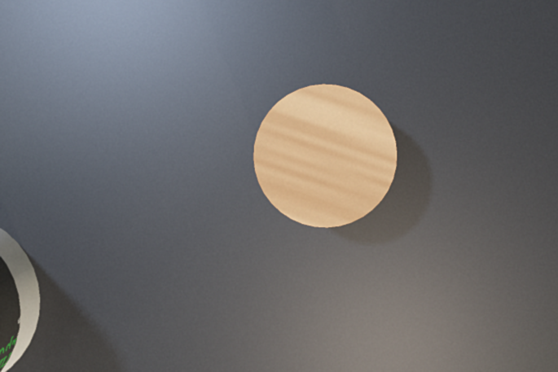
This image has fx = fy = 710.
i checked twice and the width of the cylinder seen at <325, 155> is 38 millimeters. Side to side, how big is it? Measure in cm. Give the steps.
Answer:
True size ≈ 3.8 cm (as stated)
So the width is 3.8 cm.
